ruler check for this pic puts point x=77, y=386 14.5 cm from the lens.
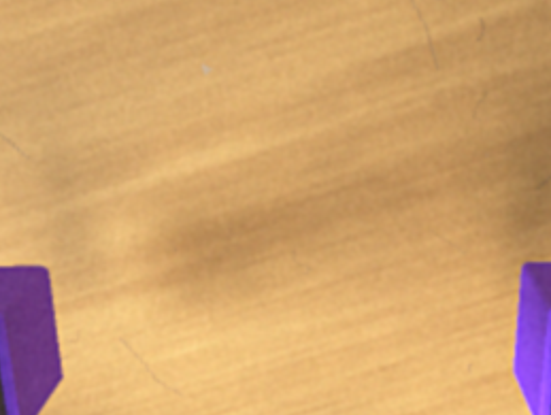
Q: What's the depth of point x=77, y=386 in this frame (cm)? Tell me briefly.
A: Depth: 14.5 cm.
